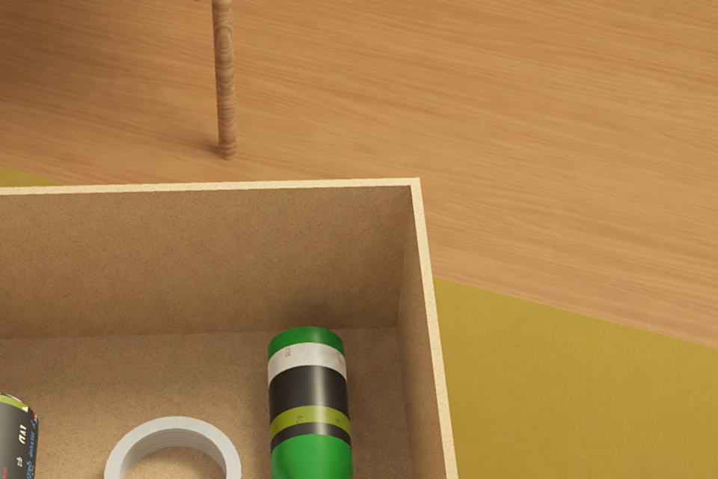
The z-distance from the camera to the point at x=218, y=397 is 42.3 inches.
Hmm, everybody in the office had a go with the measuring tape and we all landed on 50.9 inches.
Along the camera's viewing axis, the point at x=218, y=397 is 50.9 inches out.
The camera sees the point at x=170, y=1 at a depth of 116.3 inches.
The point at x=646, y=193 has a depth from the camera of 104.7 inches.
